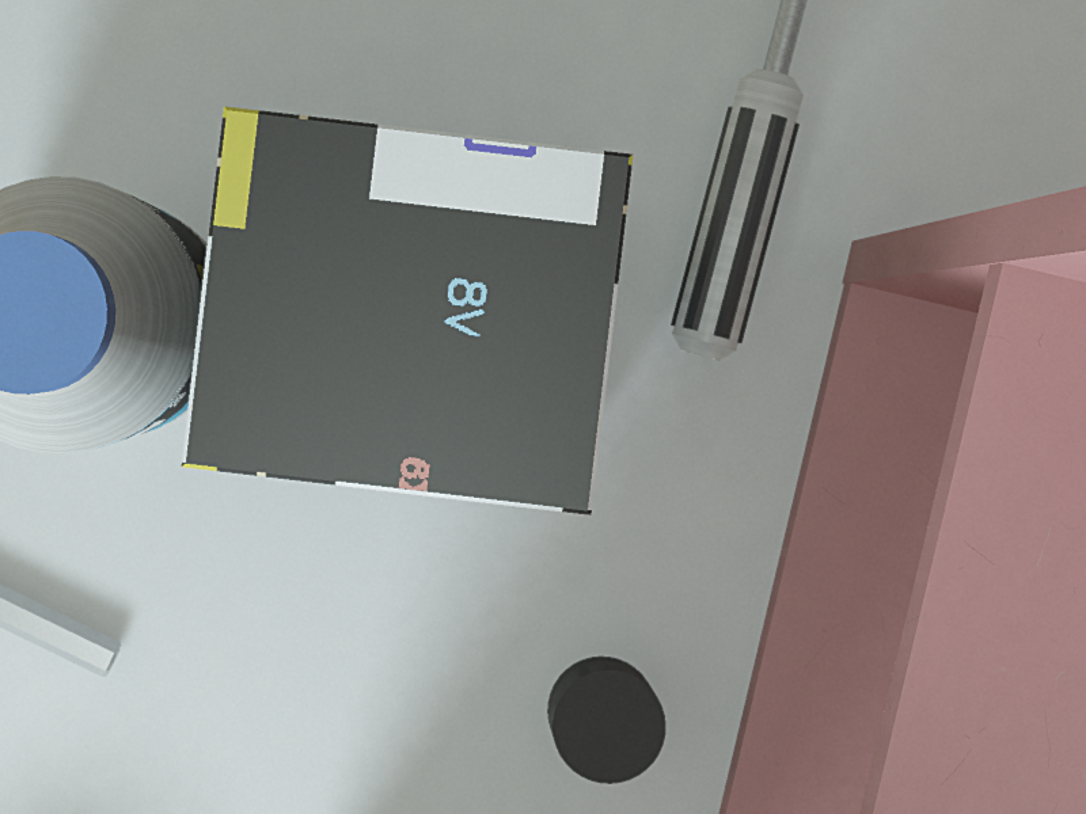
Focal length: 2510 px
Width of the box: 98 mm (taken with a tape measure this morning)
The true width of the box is 98 mm.
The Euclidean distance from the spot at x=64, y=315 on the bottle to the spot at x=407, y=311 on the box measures 81 mm.
